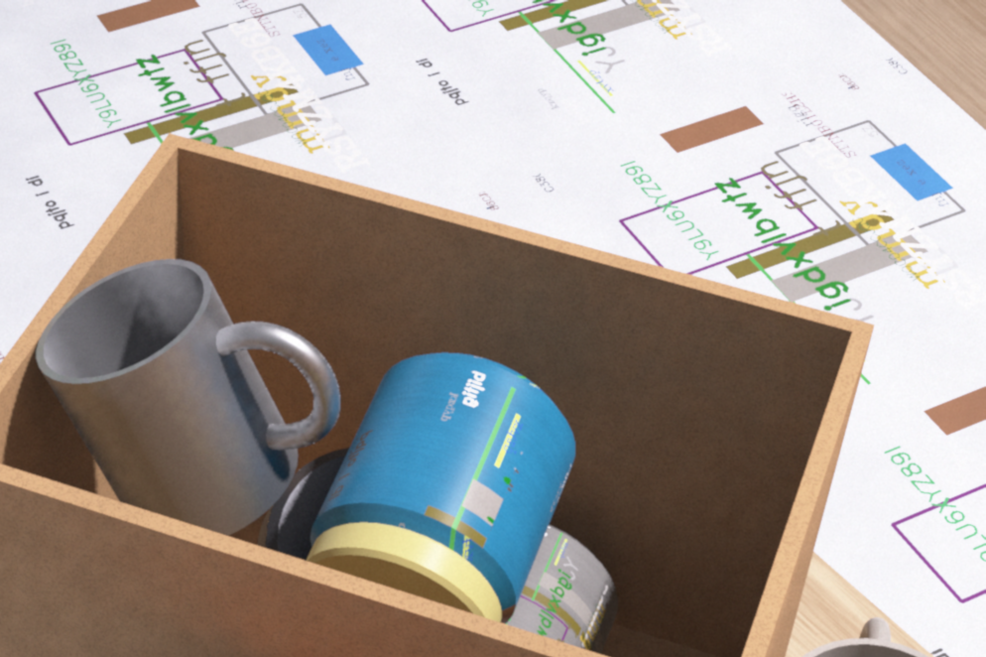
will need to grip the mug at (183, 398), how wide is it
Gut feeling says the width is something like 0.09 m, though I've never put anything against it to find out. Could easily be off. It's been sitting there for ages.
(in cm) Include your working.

Distance ≈ 80.8 cm
Edge pixels: (62, 307), (291, 479)
Apparent size = sqrt((291 - 62)^2 + (479 - 307)^2) = 286 px
Focal length ≈ 2100 px
Real size = distance * apparent size / focal length = 80.8 * 286 / 2100 = 11.0 cm
